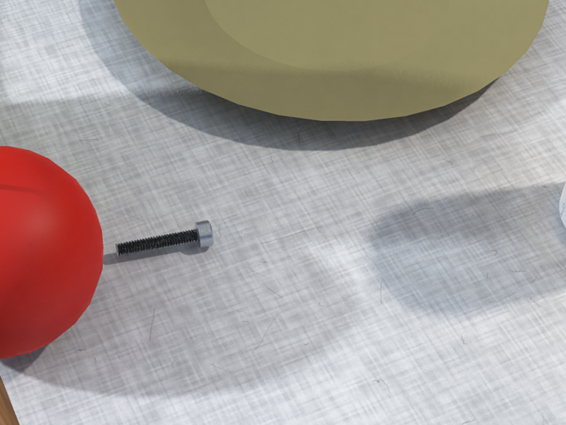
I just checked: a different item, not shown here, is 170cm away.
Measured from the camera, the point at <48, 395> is 51cm away.
